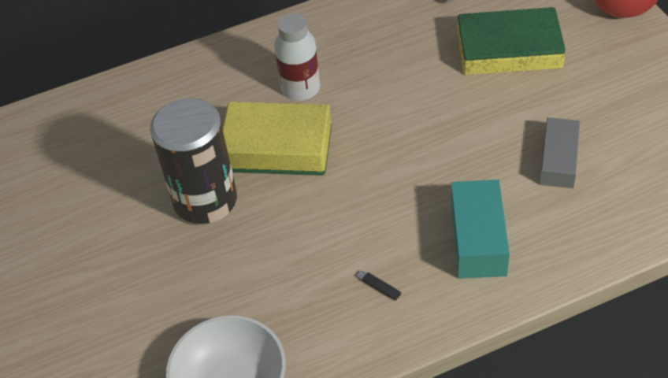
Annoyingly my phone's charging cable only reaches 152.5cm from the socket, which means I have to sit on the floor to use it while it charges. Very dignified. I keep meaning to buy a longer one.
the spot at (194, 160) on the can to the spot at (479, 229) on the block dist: 27.3cm.
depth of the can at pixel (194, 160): 97cm.
